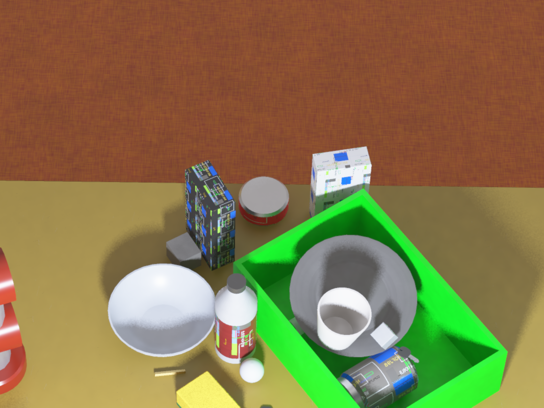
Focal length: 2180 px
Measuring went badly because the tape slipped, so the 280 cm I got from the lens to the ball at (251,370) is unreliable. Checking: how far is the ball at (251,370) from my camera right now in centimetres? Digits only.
348
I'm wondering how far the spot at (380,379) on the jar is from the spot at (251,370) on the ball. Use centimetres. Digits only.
21
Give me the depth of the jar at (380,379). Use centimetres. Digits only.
342
